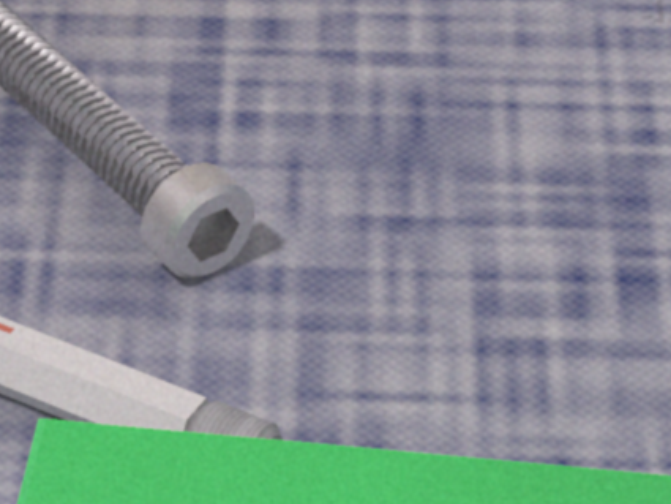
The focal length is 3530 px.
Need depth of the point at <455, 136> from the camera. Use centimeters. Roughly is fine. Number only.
42
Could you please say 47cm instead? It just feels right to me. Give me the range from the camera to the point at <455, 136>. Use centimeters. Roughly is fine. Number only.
42
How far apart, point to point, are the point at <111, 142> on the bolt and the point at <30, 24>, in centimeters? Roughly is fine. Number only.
4
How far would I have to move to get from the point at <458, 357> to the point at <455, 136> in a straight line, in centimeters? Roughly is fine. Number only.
4
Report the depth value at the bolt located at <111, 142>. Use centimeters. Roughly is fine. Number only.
40
